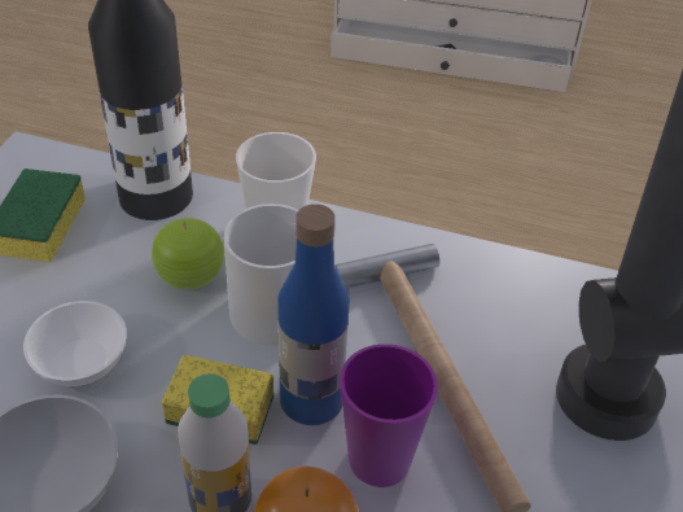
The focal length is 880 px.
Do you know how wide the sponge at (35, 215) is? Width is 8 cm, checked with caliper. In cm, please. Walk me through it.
True size ≈ 8.0 cm (given)
Answer: 8.0 cm
